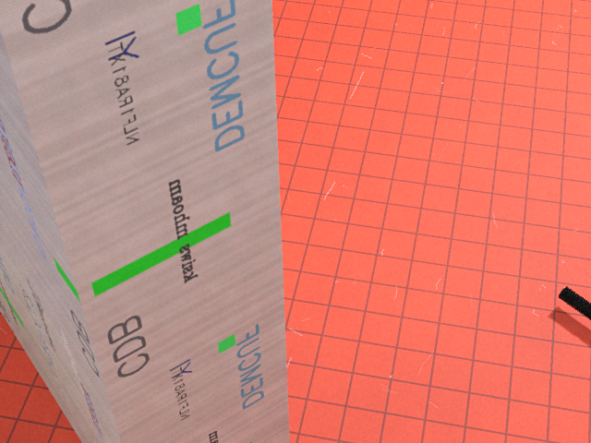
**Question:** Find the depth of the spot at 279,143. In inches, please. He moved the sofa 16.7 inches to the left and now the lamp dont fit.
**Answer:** Approximately 18.6 inches

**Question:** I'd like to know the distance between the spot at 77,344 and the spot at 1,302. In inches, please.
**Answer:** Approximately 5.3 inches

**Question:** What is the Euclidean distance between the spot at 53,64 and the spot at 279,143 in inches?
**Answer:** Approximately 11.4 inches

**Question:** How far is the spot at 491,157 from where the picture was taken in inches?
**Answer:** Approximately 18.3 inches

